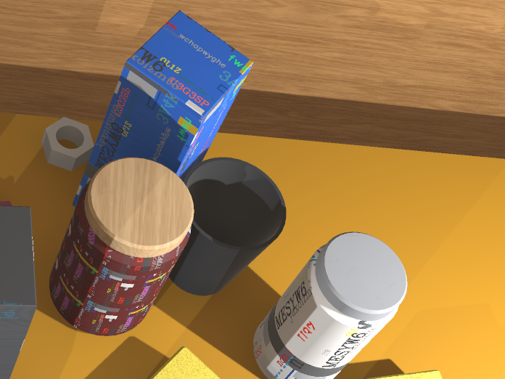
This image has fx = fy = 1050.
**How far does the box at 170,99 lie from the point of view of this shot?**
0.749 metres

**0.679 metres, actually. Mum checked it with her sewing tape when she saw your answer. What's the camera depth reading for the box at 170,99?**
0.679 metres

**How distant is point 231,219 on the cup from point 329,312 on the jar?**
0.147 metres

